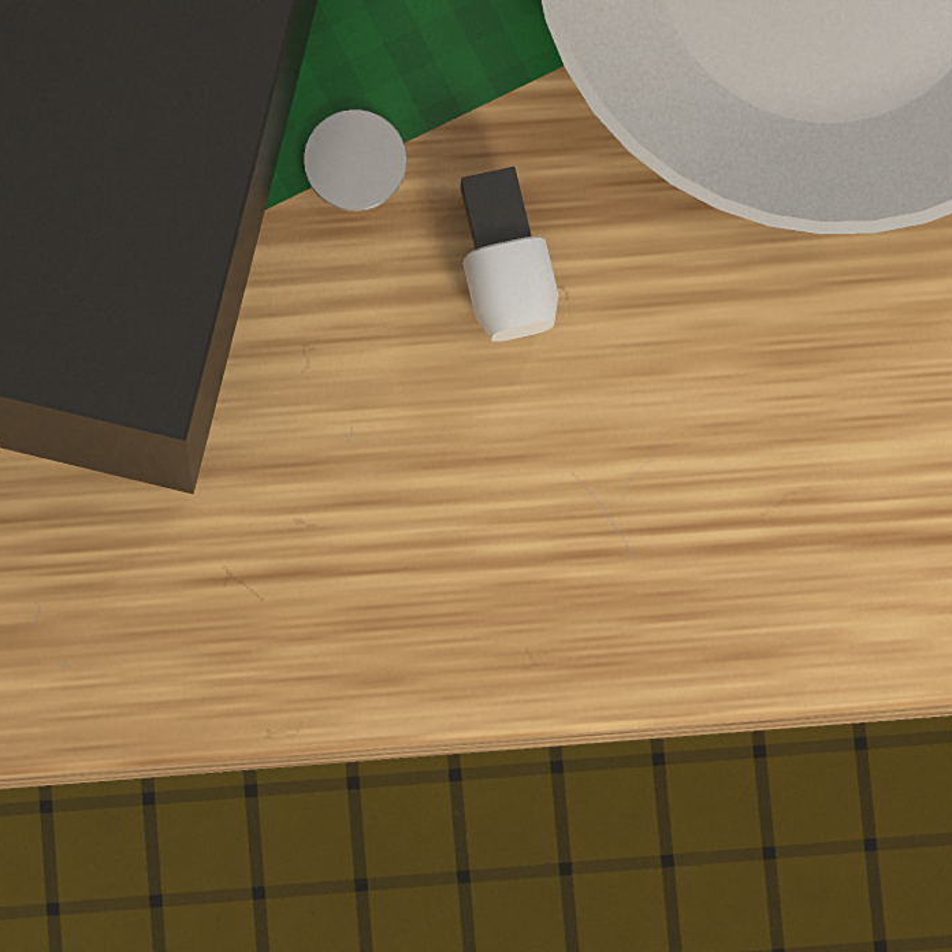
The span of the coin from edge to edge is 0.9 inches.
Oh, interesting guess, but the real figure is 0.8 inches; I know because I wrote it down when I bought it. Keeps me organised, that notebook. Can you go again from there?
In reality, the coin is 0.8 inches wide.
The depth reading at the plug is 32.1 inches.
